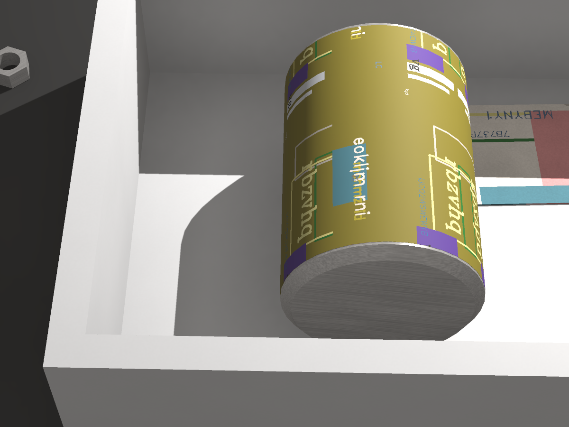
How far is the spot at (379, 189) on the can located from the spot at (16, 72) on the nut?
203 mm
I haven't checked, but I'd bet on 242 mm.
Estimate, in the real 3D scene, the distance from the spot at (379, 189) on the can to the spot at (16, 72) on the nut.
203 mm
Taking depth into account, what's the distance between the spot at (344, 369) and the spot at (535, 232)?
151 mm
